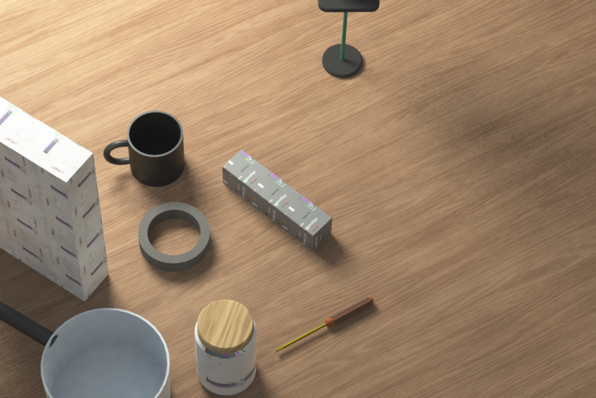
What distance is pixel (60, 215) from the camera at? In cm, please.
About 241 cm
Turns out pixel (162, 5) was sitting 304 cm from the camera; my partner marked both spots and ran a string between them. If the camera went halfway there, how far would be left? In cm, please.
152 cm
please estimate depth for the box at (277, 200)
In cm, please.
About 279 cm
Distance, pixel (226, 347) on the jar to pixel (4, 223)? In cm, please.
About 40 cm
